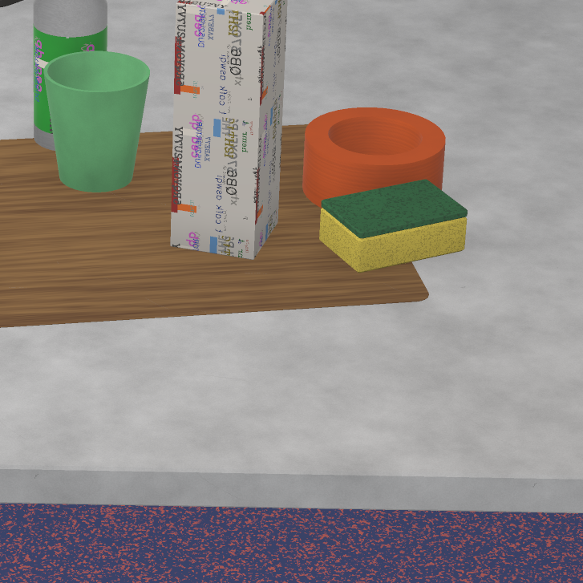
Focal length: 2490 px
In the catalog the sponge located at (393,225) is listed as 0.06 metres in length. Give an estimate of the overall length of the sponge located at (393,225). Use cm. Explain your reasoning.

Real size ≈ 6.0 cm (as stated)
No estimate is needed, so the answer is 6.0 cm.
